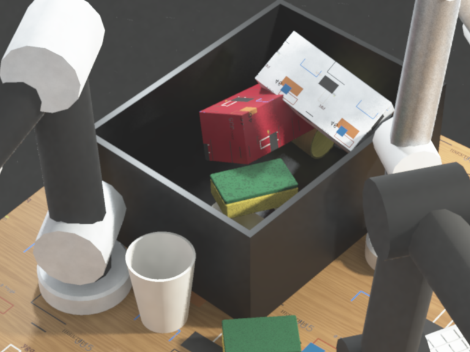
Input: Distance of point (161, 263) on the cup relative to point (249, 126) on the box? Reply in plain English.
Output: Around 21 centimeters, point to point.
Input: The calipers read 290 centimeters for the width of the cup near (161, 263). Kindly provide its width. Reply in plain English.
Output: It looks closer to 8 centimeters, so I'd double-check that 290 centimeters.
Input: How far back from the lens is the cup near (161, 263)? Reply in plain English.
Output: Its depth is about 195 centimeters.
